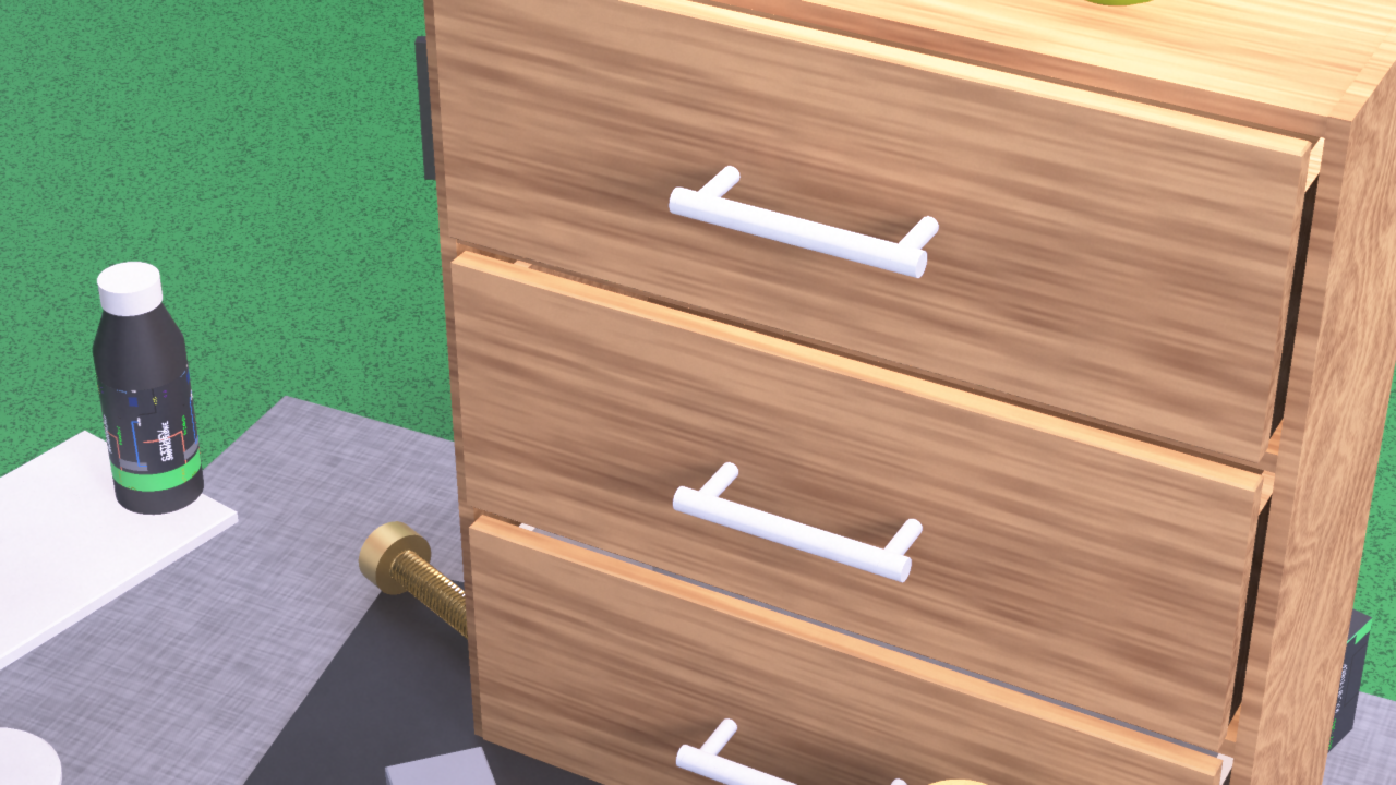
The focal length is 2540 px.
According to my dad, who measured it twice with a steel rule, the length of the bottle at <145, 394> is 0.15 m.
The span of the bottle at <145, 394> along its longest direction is 0.15 m.
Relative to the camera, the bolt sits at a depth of 1.6 m.
